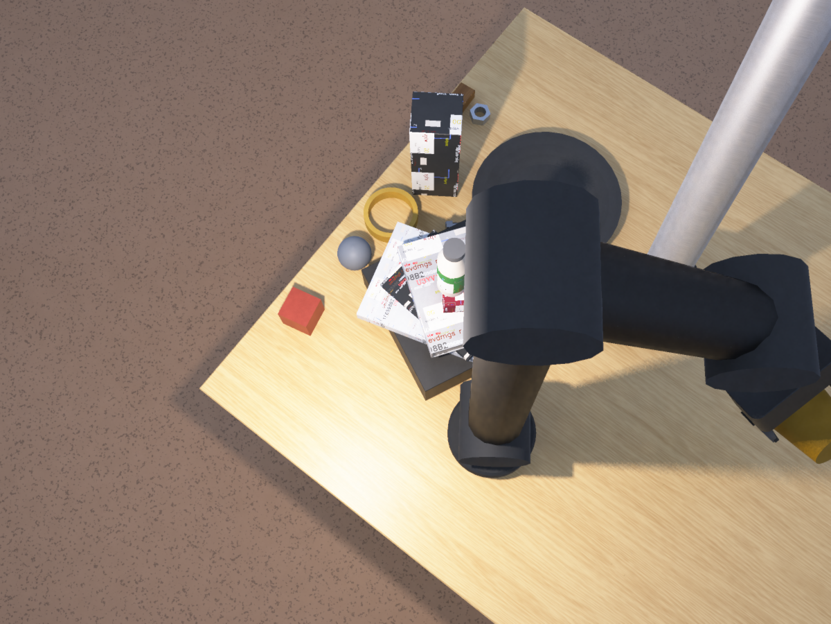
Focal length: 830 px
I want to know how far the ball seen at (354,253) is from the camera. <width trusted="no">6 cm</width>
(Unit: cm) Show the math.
True size ≈ 5.5 cm
Edge pixels: (337, 253), (371, 253)
Apparent size = 371 - 337 = 34 px
Distance from the camera = focal length * true size / apparent size = 830 * 5.5 / 34 = 134.3 cm
